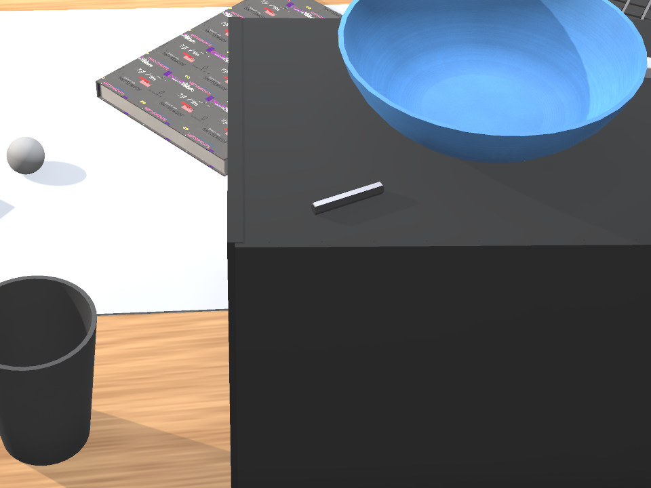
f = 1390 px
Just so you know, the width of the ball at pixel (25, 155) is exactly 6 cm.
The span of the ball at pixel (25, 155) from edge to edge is 6 cm.
